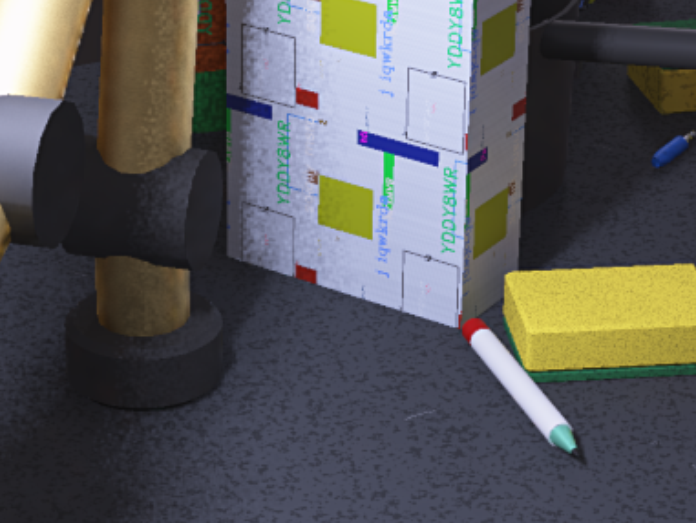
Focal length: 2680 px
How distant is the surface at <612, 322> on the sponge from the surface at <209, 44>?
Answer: It comes to 1.2 ft.
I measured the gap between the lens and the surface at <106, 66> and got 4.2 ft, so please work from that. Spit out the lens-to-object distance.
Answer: It's 4.2 ft.
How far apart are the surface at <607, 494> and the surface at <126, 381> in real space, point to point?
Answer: 0.8 ft
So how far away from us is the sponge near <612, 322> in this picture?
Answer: 4.4 ft from the camera.
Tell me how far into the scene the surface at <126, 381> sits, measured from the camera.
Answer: 4.3 ft.
